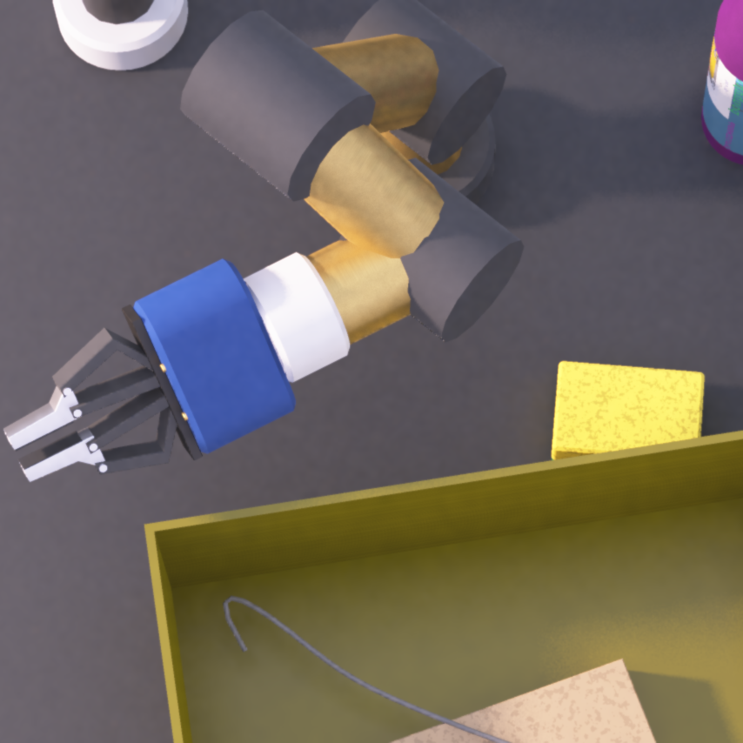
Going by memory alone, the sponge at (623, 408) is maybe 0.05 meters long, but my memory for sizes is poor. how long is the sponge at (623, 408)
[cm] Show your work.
Distance from the camera ≈ 198.9 cm
Edge pixels: (555, 410), (701, 422)
Size in pixels = sqrt((701 - 555)^2 + (422 - 410)^2) = 146 px
Focal length ≈ 3160 px
Real size = distance from the camera * size in pixels / focal length = 198.9 * 146 / 3160 = 9.2 cm
